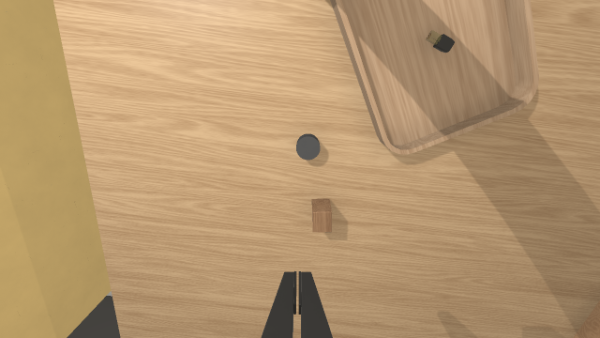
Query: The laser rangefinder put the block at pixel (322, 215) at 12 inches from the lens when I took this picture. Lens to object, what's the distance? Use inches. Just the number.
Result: 12
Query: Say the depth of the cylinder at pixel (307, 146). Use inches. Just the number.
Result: 11.7
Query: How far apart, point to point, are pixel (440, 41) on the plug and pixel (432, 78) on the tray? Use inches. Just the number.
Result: 1.5
